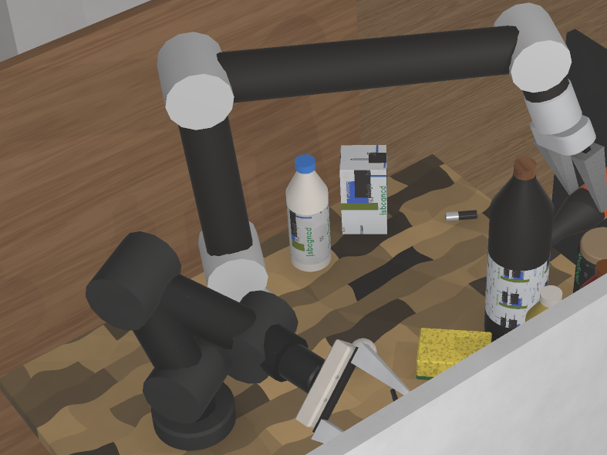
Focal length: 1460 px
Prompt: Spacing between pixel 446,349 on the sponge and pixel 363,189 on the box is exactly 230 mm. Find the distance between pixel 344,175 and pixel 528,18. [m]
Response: Approximately 0.29 metres.

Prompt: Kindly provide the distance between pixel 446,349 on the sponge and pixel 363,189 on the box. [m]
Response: 0.23 metres.

